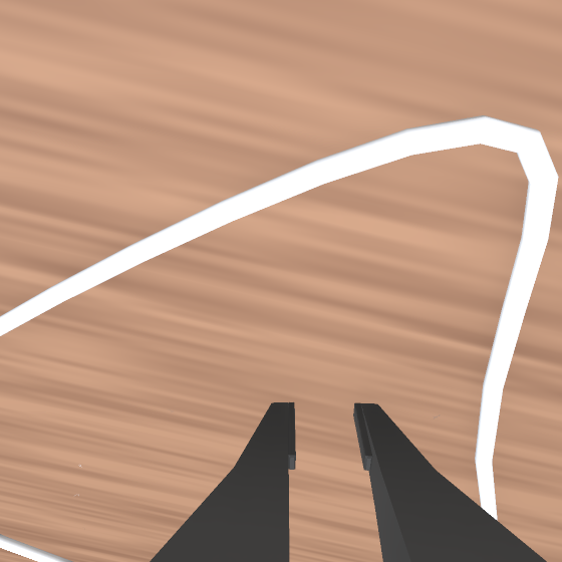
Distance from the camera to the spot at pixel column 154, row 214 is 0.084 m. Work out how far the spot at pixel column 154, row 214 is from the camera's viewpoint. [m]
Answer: 0.084
